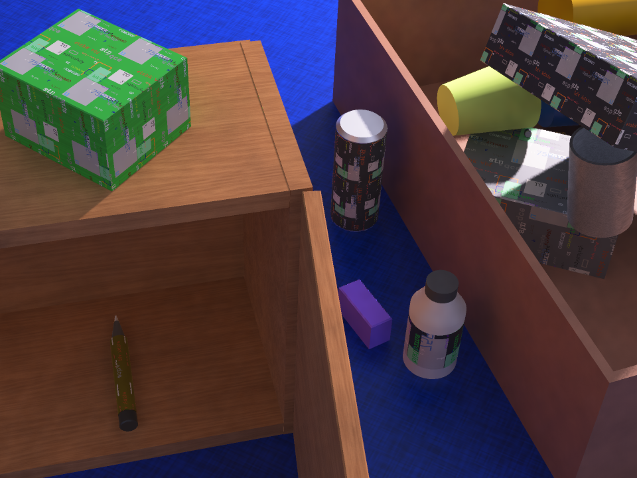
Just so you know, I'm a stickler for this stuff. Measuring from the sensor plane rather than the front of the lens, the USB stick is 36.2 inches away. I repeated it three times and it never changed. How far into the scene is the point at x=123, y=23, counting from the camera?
59 inches.
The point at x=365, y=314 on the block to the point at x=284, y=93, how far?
15.8 inches.
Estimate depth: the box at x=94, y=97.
31.1 inches.
